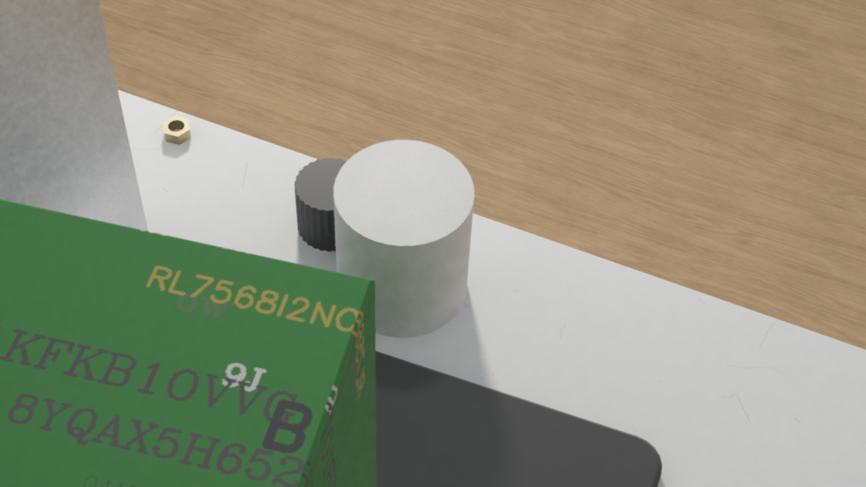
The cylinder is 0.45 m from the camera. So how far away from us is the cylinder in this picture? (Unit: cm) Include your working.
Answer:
Distance from the camera: about 45.0 cm (your figure)
There's nothing to calculate: the depth is 45.0 cm.
